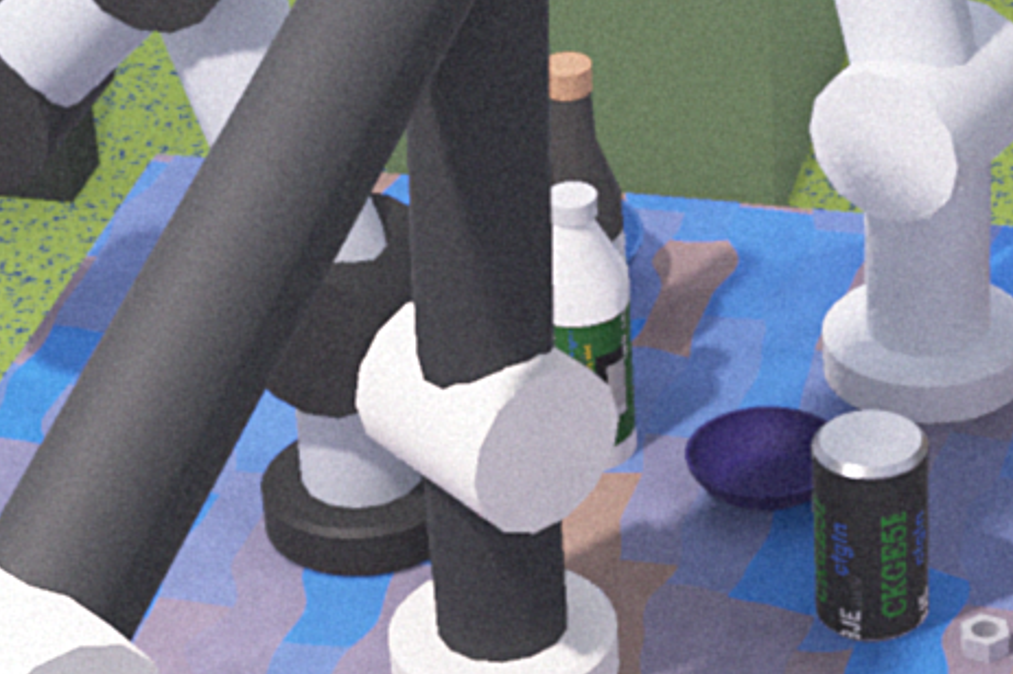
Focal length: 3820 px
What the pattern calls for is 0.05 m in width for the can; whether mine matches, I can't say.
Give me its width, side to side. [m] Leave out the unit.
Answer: 0.06
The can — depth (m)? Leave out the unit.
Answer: 2.16
